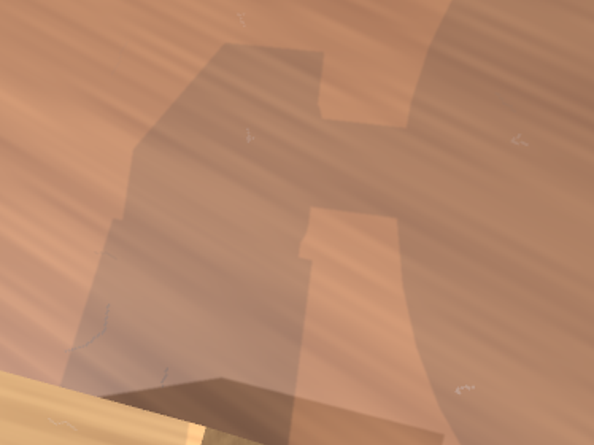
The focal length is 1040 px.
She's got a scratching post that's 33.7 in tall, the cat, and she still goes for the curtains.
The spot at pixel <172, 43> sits 7.5 in from the camera.
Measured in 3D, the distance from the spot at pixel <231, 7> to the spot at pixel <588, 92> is 2.6 in.
